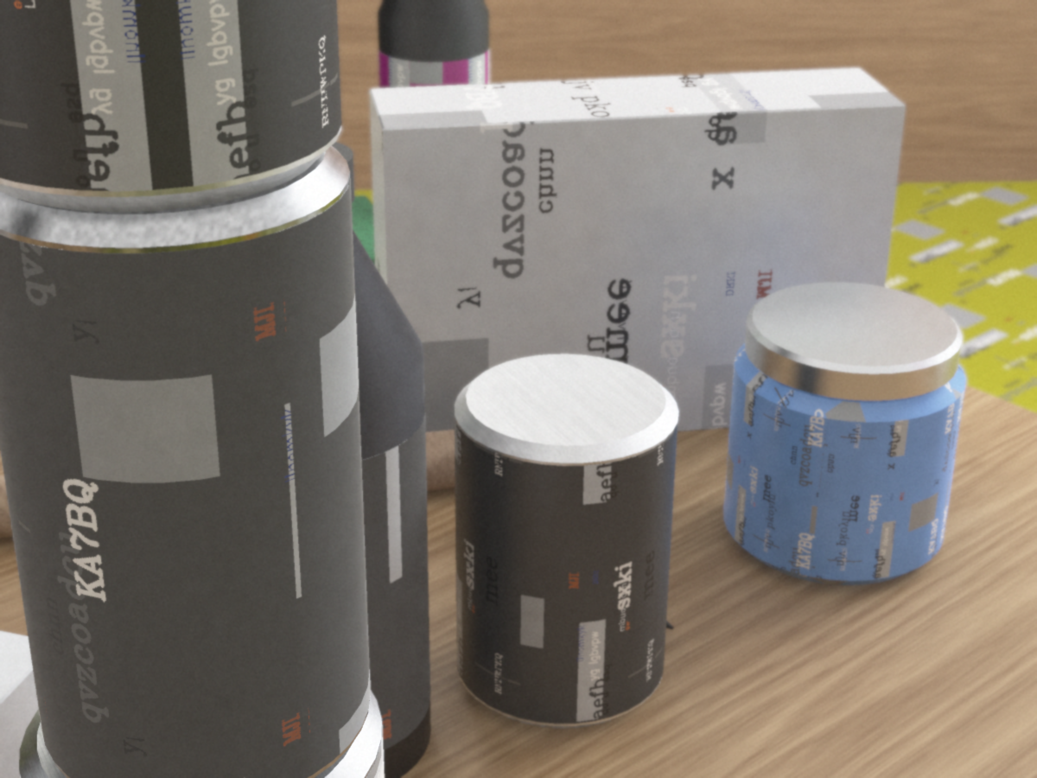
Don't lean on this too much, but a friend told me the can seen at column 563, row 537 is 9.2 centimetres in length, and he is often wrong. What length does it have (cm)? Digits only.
12.6
